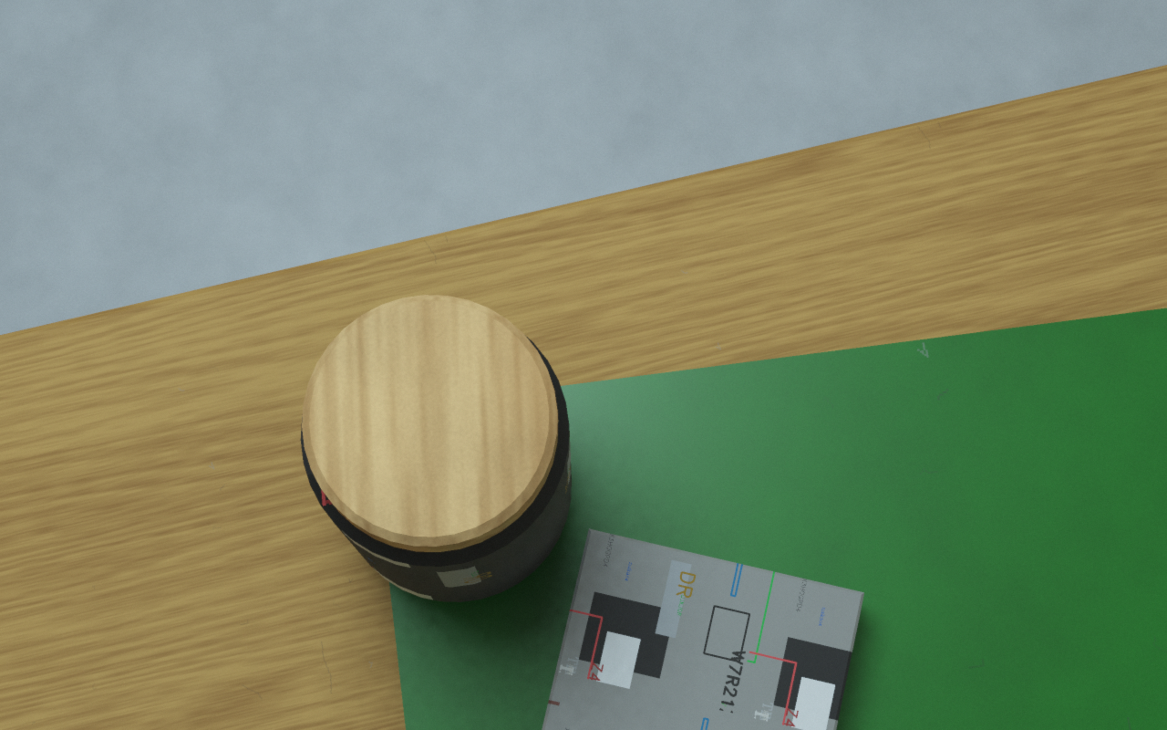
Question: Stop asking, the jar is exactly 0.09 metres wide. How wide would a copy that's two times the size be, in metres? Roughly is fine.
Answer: 0.18 metres

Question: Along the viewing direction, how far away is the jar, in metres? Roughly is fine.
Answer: 0.69 metres

